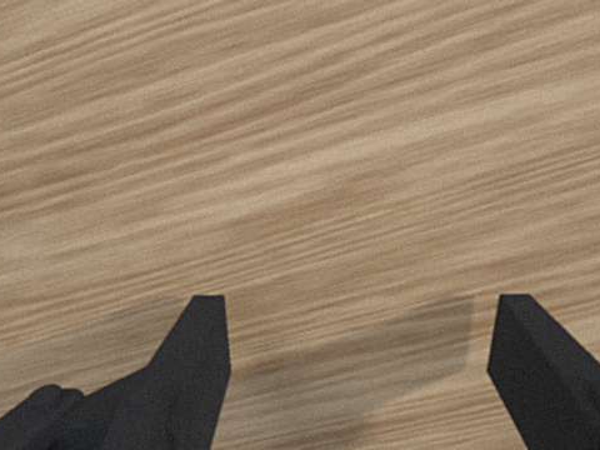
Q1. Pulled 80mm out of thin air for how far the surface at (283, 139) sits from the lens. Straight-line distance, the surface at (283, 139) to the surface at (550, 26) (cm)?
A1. 6 cm

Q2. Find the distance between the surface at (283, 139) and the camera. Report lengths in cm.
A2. 9.8 cm

